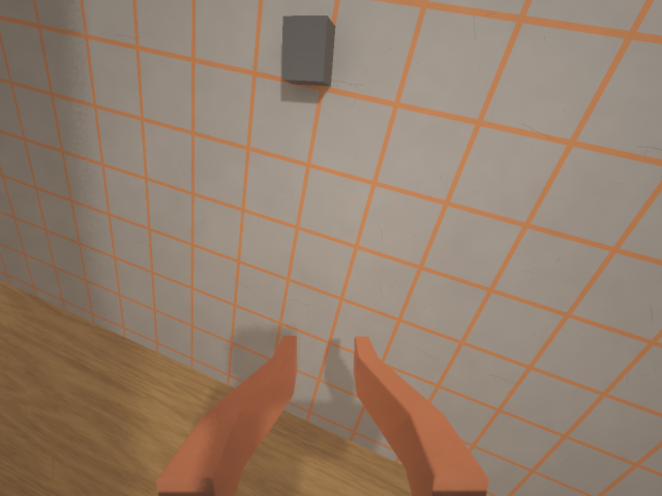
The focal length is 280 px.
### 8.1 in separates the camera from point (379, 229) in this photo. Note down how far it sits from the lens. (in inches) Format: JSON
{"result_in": 8.1}

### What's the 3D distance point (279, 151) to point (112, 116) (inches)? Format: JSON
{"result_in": 6.3}

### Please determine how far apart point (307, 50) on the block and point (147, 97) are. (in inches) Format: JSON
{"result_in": 5.8}

